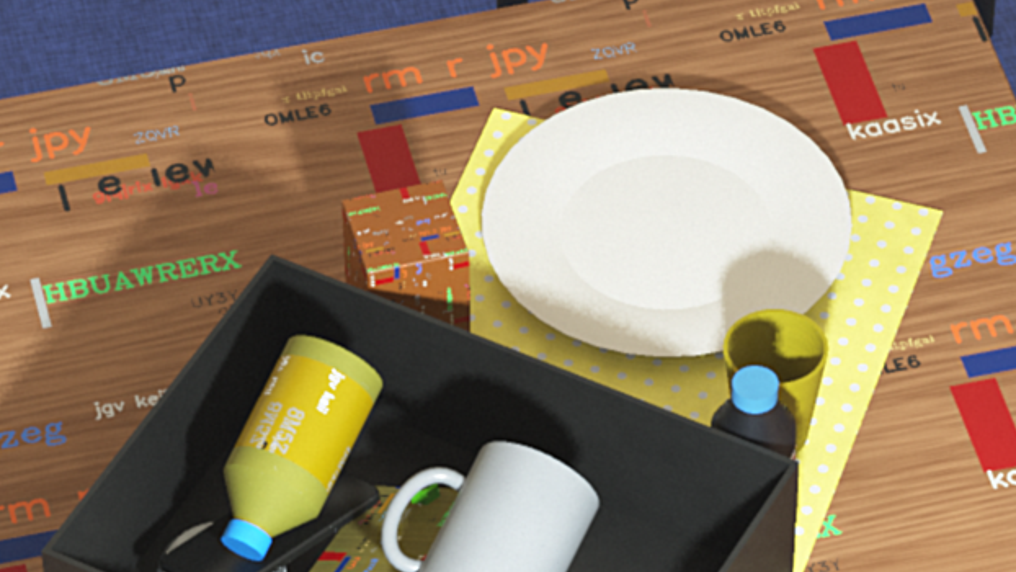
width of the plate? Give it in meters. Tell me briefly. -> roughly 0.26 m
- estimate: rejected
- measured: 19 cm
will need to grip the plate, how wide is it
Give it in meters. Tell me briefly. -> Using the given value, 0.19 m.
